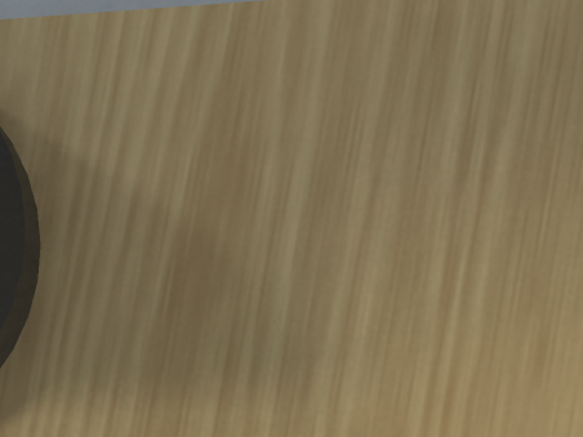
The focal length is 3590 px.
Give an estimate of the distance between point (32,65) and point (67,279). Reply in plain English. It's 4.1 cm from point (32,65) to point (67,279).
A string stretched from point (32,65) to point (67,279) would measure 4.1 cm.
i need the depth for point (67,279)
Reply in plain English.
The camera sees point (67,279) at a depth of 67.1 cm.
